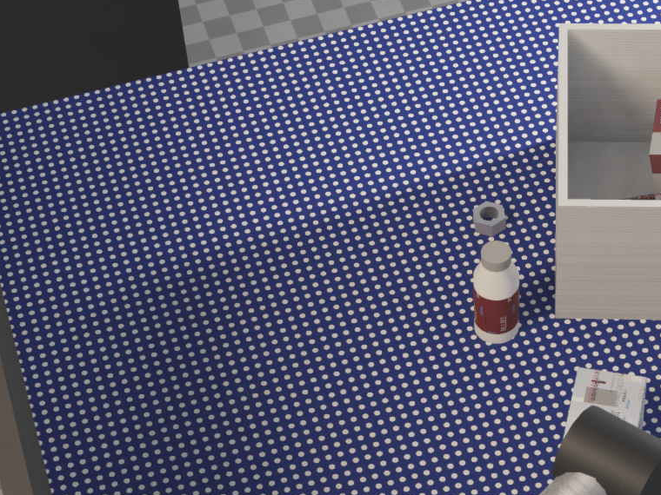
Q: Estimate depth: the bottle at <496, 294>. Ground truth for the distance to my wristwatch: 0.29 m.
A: 2.03 m
